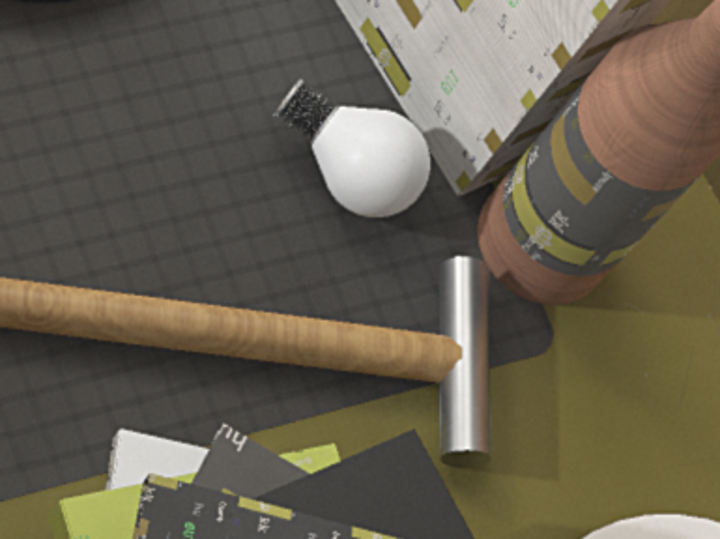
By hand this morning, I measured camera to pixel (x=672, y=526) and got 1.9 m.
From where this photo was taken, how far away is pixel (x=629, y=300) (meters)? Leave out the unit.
1.96
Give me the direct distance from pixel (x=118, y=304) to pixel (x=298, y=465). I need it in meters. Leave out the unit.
0.12
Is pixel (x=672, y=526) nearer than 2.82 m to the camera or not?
yes
